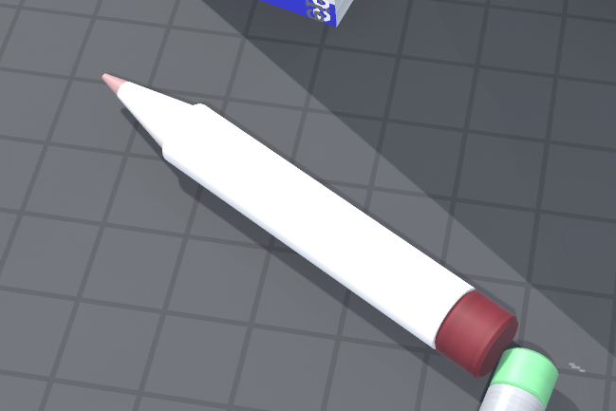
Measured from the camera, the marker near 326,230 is 356 mm away.
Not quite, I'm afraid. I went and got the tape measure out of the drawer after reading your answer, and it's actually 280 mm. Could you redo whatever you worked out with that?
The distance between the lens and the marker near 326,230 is 280 mm.
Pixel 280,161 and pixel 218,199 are 19 mm apart.
